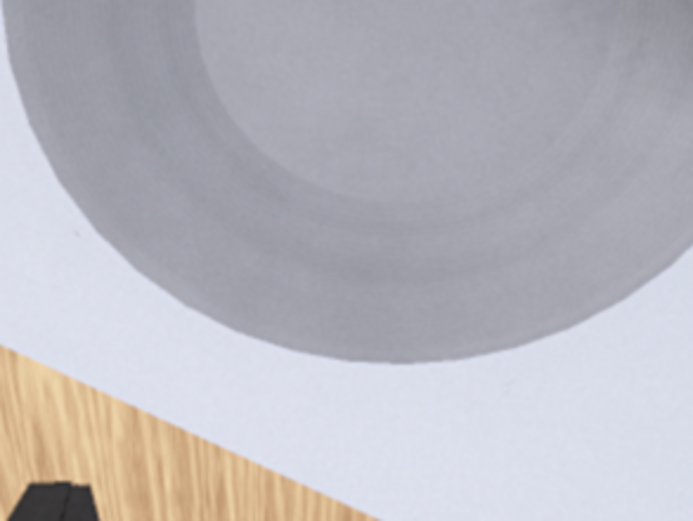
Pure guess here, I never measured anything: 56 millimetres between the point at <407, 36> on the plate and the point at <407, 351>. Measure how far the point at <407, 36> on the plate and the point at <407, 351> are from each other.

~73 millimetres

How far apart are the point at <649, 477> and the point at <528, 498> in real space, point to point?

~35 millimetres

